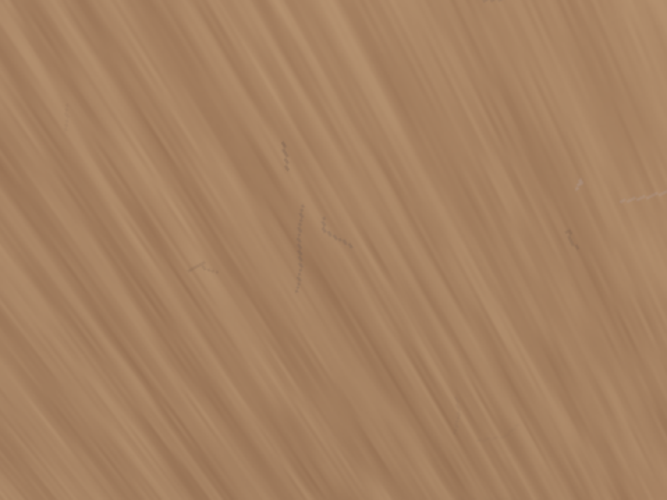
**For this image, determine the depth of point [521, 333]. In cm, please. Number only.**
11

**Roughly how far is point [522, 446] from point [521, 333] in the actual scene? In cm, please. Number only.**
1.9

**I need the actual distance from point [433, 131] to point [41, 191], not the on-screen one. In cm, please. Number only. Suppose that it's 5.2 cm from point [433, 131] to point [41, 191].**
5.2

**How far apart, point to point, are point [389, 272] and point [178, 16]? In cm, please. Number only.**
4.2

